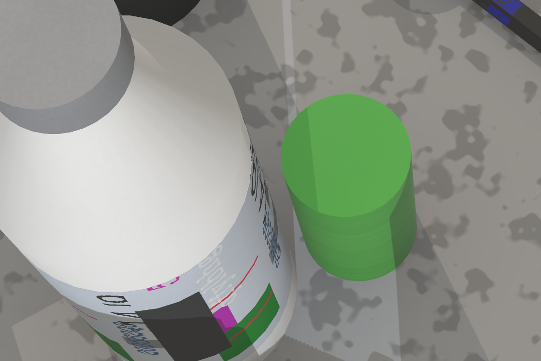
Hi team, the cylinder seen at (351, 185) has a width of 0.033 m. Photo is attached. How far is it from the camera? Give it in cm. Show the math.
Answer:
Physical size ~ 3.3 cm (your figure)
Endpoints: (291, 199), (412, 175)
Size in the image = sqrt((412 - 291)**2 + (199 - 175)**2) = 123 px
Focal length ~ 1540 px
Distance from the camera = focal length * physical size / size in the image = 1540 * 3.3 / 123 = 41.3 cm
